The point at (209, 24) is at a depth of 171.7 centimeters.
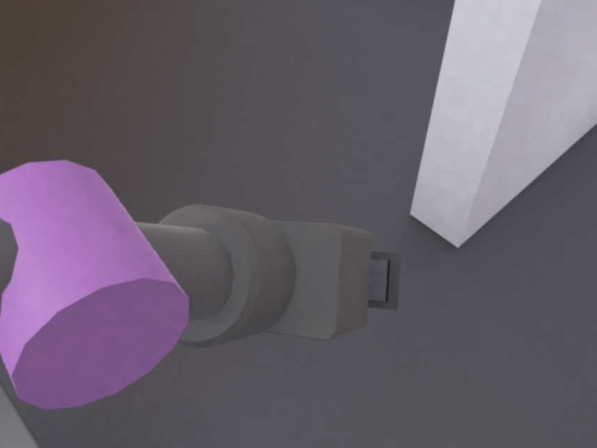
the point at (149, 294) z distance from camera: 12.1 centimeters
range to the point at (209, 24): 171.7 centimeters
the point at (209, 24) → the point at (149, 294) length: 172.9 centimeters
